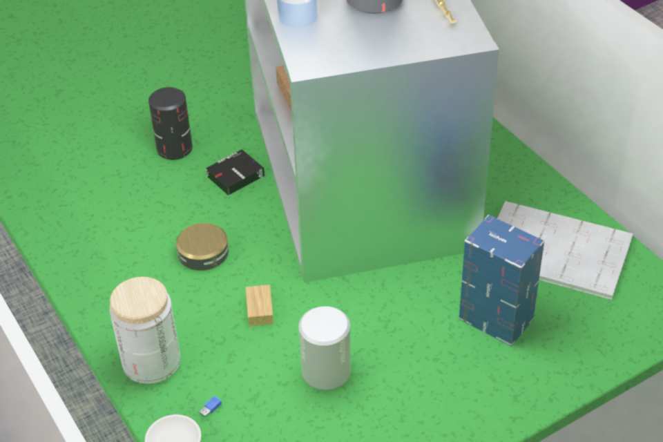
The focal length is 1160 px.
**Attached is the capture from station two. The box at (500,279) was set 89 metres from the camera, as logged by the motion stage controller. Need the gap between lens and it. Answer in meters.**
It looks closer to 1.7 metres, so I'd double-check that 89 metres.

